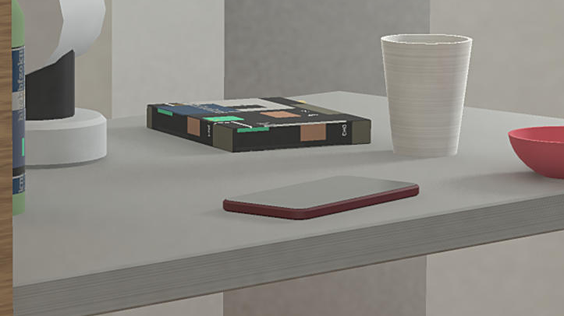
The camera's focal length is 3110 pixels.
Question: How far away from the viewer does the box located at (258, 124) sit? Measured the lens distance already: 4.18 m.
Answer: 4.18 m.

